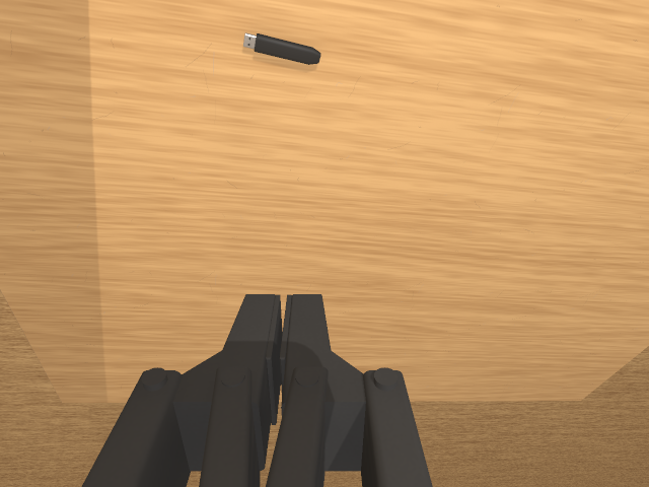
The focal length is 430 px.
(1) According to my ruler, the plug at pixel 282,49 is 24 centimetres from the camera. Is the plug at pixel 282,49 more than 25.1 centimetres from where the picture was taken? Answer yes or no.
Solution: No.
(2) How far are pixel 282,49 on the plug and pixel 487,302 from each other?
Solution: 31.8 centimetres.
